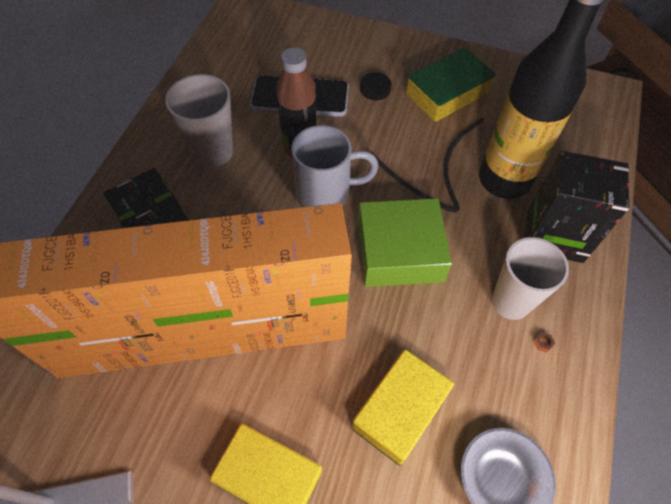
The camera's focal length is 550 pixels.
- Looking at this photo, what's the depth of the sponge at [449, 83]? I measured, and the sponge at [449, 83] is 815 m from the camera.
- I think there's been a mix-up: it looks like 815 mm, not 815 m.
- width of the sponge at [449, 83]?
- 80 mm.
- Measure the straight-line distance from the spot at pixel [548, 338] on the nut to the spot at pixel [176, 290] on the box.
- 430 mm.
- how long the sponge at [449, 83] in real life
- 119 mm.
